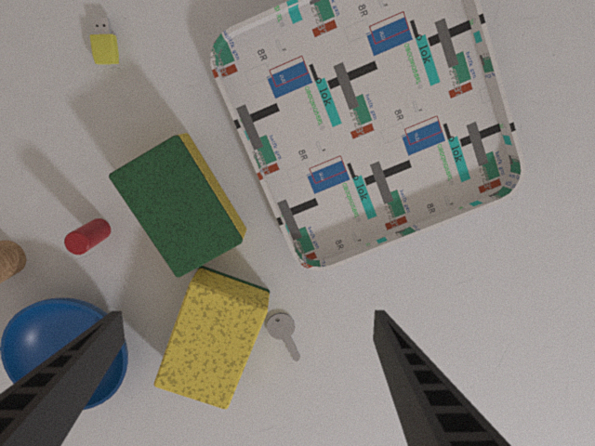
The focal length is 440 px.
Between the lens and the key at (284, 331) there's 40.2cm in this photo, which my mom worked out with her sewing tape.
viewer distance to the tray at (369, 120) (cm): 35.6
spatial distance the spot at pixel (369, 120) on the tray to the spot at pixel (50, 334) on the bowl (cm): 34.3
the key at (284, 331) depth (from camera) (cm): 40.2
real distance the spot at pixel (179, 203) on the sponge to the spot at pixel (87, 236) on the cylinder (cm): 7.6
